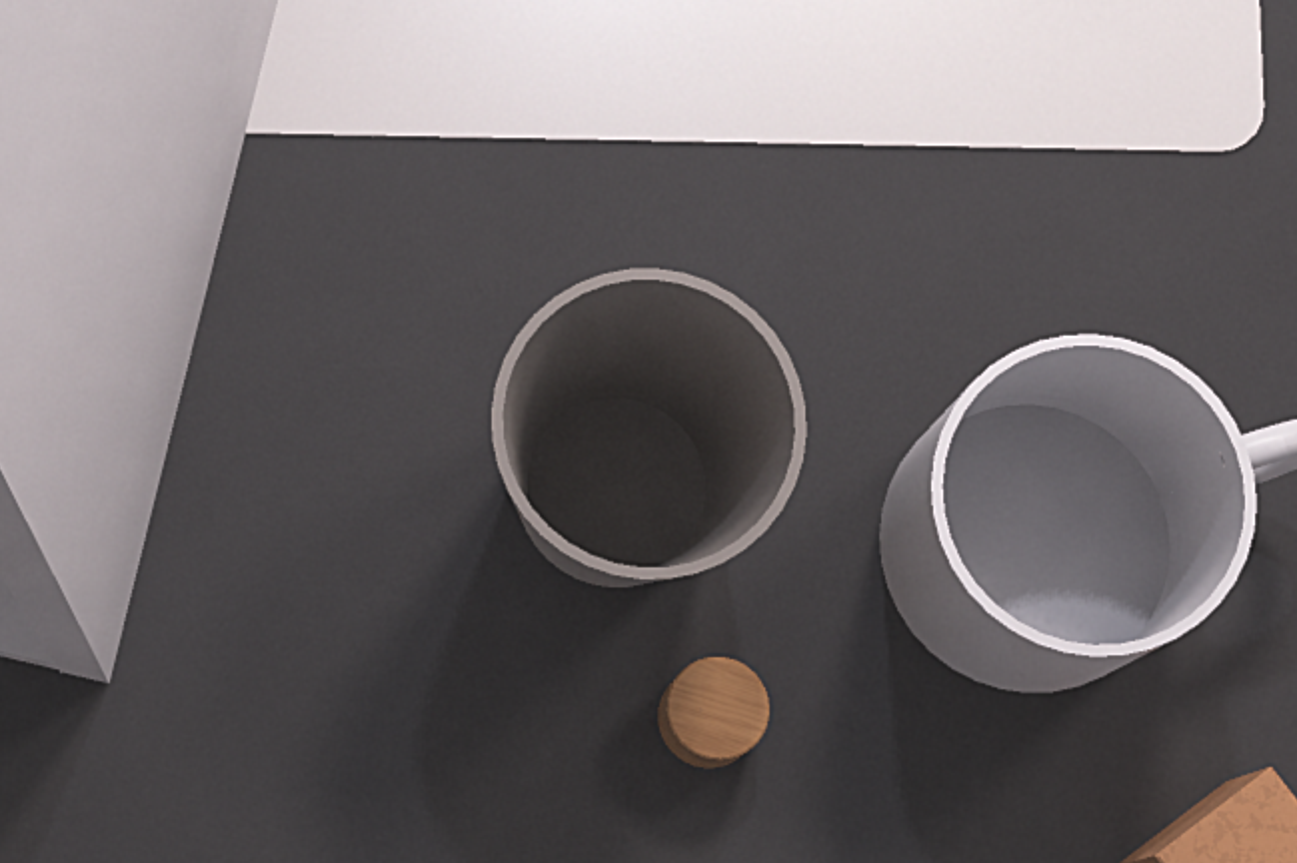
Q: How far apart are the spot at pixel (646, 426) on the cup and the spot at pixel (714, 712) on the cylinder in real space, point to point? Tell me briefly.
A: ~9.1 cm
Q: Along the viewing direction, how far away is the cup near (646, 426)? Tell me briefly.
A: Close to 109.3 cm.
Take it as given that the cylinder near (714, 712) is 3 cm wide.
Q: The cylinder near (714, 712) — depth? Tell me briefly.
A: 101 cm from the camera.
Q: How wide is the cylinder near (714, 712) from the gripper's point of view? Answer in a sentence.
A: The stated value is 3 cm.
